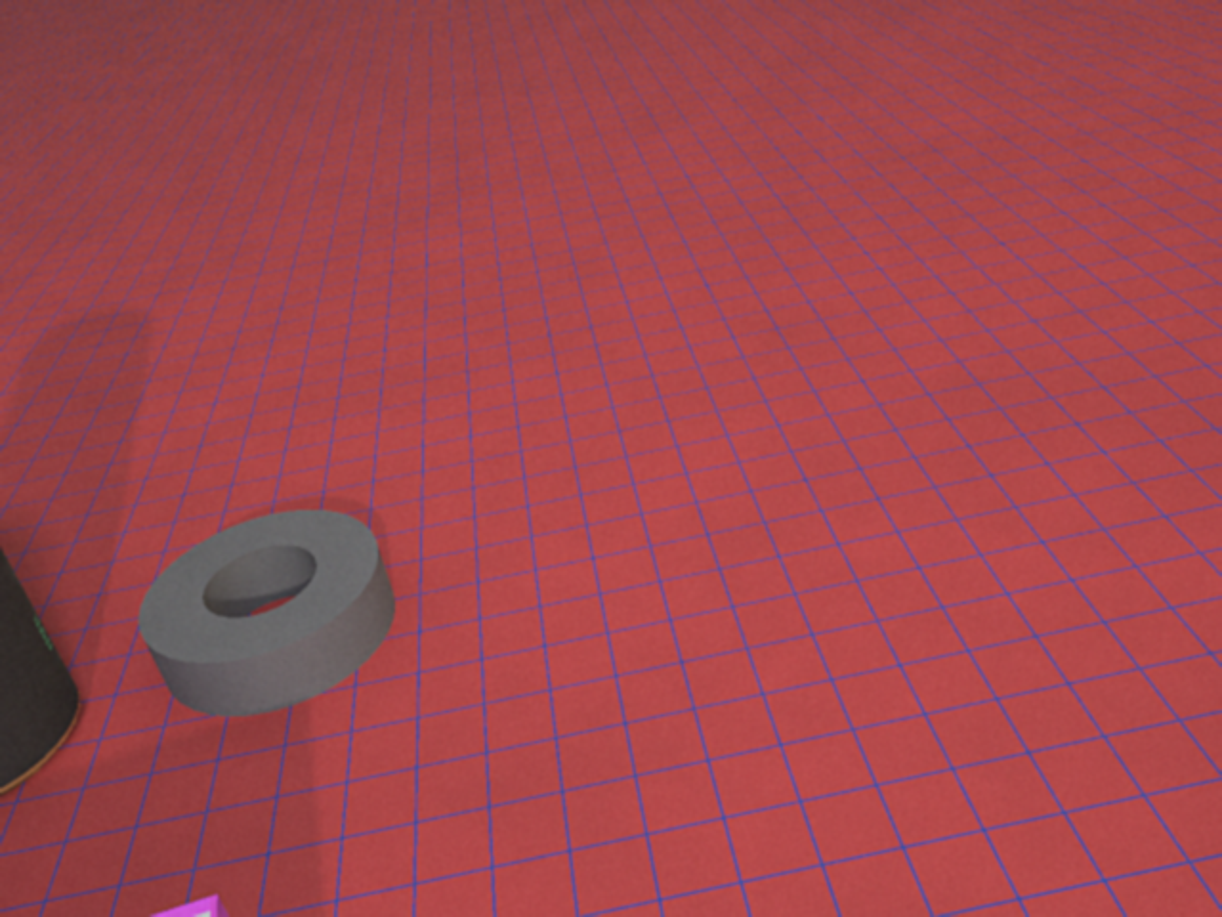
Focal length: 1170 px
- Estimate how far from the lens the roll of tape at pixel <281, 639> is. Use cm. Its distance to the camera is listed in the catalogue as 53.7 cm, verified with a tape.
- 53.7 cm
